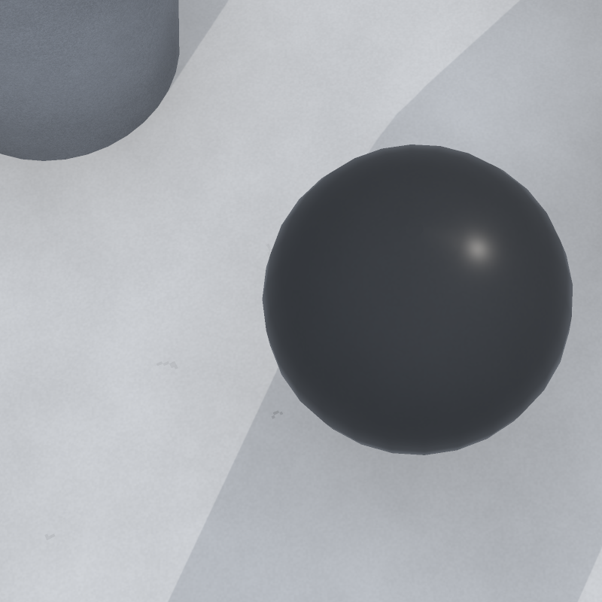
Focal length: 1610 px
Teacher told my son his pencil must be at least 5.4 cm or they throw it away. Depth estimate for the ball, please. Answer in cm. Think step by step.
True size: about 6.4 cm
Opposite edges: (269, 257), (565, 341)
Apparent size = sqrt((565 - 269)^2 + (341 - 257)^2) = 308 px
Distance from the camera = focal length * true size / apparent size = 1610 * 6.4 / 308 = 33.5 cm
